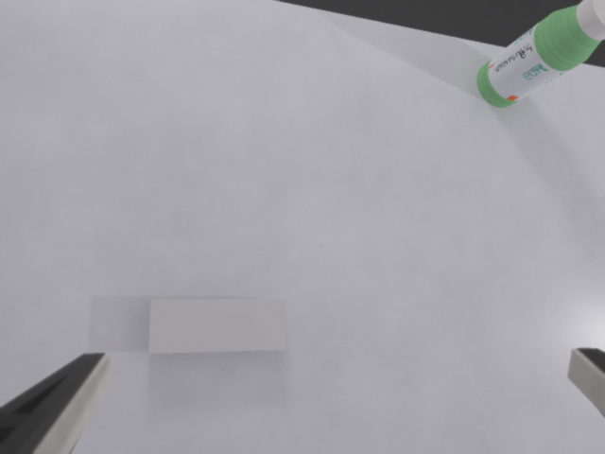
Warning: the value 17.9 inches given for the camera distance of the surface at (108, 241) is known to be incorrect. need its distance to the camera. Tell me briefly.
The depth is 12 inches.
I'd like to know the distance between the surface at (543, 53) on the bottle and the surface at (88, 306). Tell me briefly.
14.1 inches
